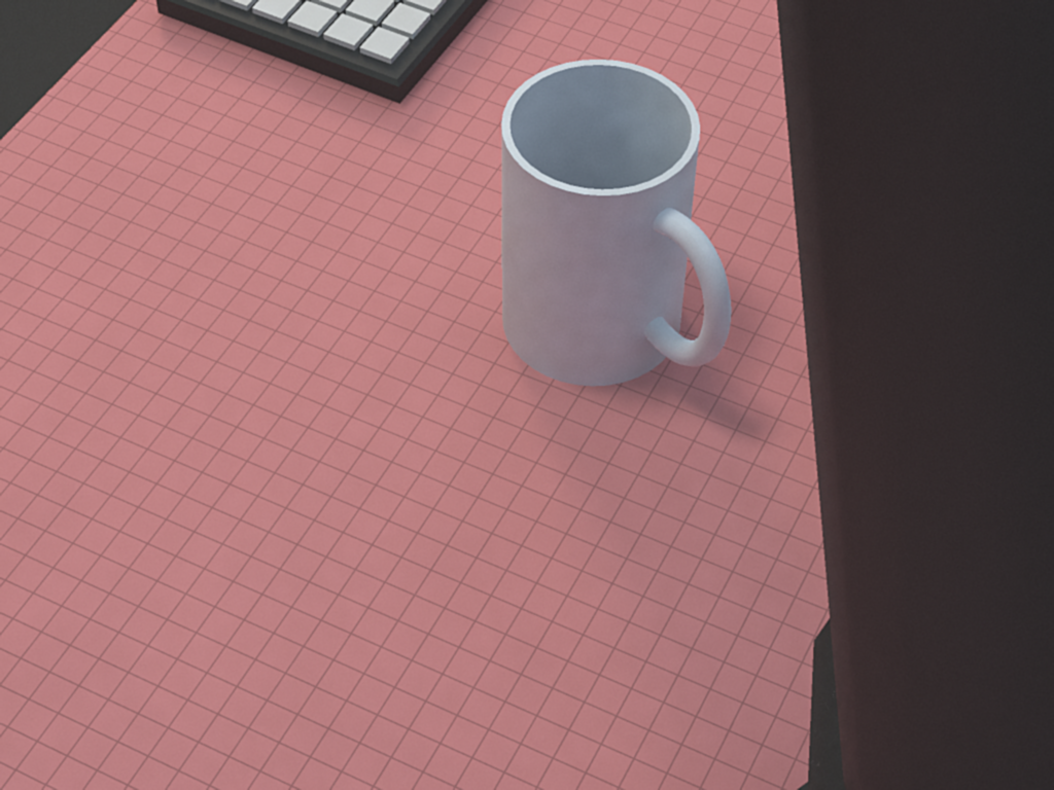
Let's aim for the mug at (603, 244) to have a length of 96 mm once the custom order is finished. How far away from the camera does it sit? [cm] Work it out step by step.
Physical size: about 12.6 cm
Edges: (614, 60), (617, 382)
Apparent size = sqrt((617 - 614)^2 + (382 - 60)^2) = 322 px
Focal length: about 1980 px
Depth = focal length * physical size / apparent size = 1980 * 12.6 / 322 = 77.5 cm
